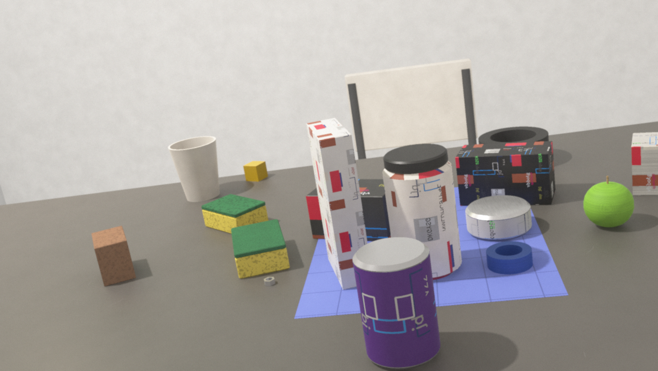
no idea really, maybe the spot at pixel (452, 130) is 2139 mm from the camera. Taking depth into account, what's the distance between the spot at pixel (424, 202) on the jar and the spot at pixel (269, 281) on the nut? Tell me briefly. 228 mm
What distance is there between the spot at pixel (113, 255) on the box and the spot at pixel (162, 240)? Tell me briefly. It comes to 151 mm.
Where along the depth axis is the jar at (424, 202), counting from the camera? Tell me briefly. Close to 853 mm.
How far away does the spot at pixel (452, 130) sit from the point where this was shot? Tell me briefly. Close to 2520 mm.
